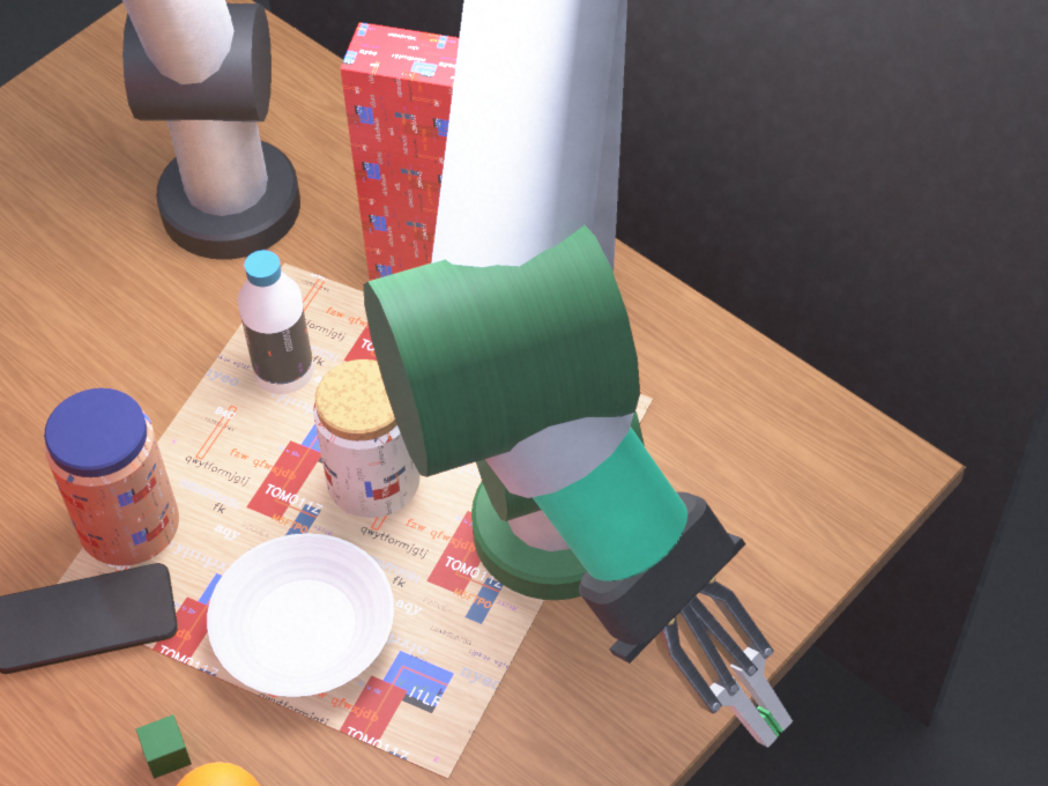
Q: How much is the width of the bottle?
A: ~5 centimeters
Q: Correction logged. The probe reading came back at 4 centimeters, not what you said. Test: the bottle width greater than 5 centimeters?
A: No
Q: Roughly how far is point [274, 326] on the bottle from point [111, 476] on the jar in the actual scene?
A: ~16 centimeters
